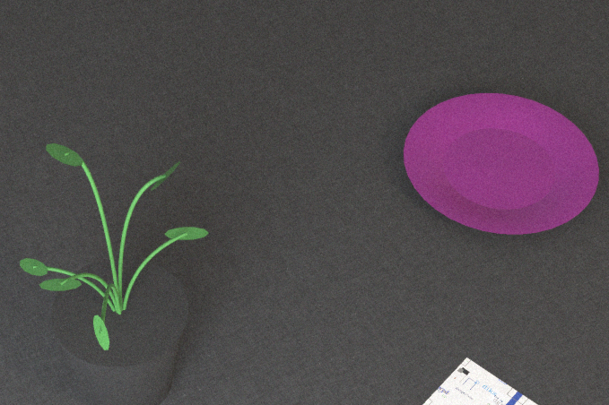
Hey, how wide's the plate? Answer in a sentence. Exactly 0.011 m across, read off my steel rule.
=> It looks closer to 0.25 m, so I'd double-check that 0.011 m.
